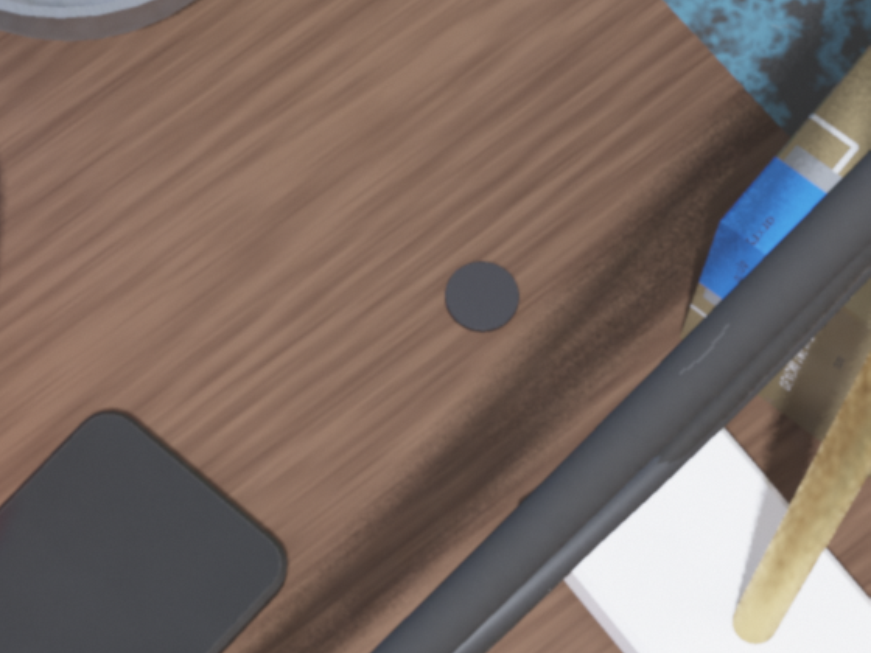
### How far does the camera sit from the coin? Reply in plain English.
The coin sits 75.7 cm from the camera.

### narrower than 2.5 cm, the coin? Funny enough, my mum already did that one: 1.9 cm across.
yes

